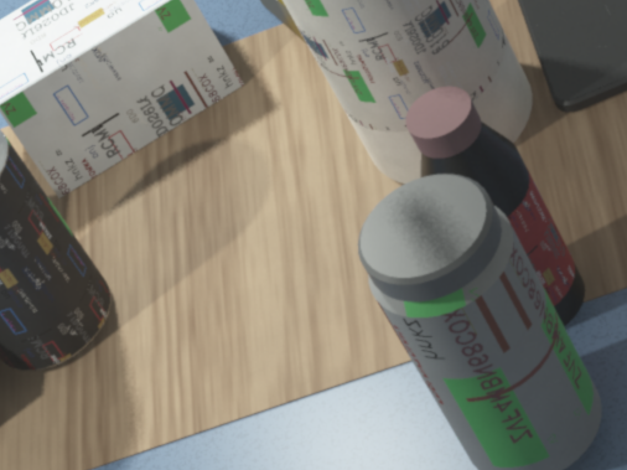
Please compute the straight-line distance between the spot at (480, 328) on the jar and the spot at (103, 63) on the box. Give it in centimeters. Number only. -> 36.1
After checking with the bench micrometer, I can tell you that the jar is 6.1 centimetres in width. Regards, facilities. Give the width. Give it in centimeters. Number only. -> 6.1
